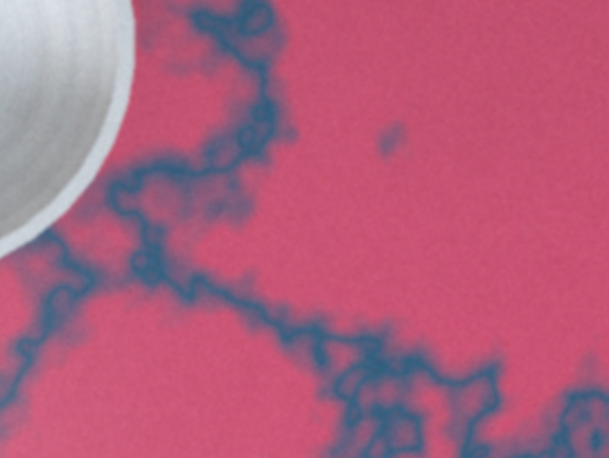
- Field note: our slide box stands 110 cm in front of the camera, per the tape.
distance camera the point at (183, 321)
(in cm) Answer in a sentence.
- I'd estimate 22.5 centimeters.
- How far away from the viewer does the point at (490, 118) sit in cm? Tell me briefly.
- About 23.9 centimeters.
